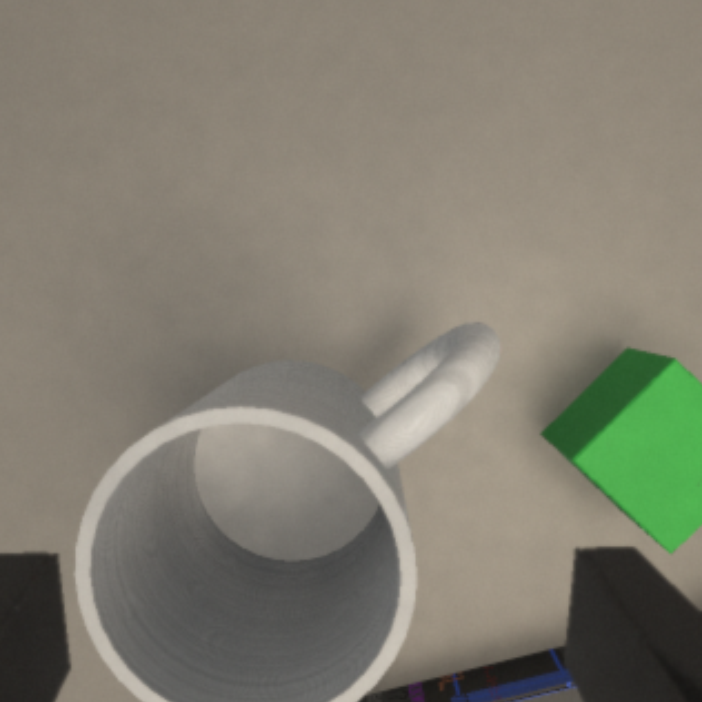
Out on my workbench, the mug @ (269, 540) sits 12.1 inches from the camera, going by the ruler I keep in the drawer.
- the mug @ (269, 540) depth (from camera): 12.1 inches.
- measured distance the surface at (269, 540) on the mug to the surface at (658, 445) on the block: 6 inches.
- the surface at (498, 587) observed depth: 12.3 inches.
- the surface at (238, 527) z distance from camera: 12.1 inches.
